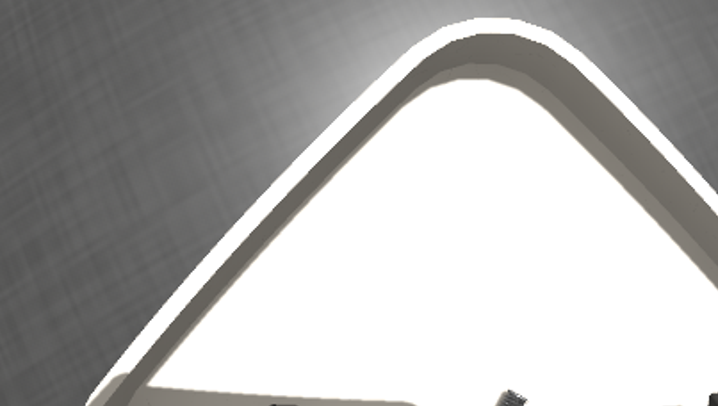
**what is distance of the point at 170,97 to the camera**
0.155 metres

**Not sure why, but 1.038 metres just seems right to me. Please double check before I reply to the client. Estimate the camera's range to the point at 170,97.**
0.155 metres

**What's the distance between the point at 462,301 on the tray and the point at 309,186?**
0.045 metres

